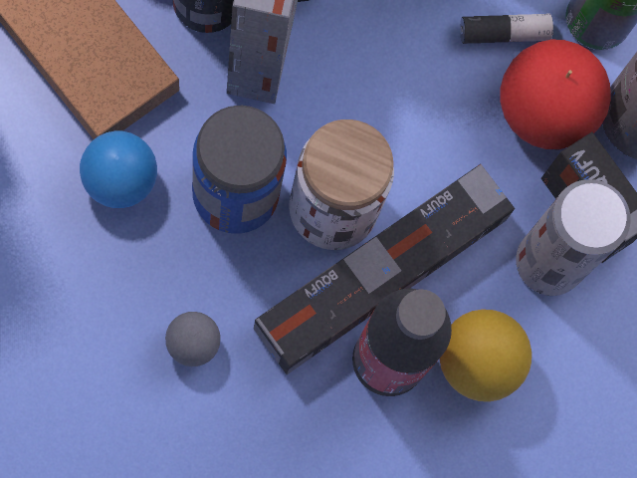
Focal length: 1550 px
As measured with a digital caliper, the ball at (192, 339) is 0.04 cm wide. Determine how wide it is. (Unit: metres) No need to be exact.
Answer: Roughly 0.04m. The 0.04 cm figure must have the wrong number or unit.
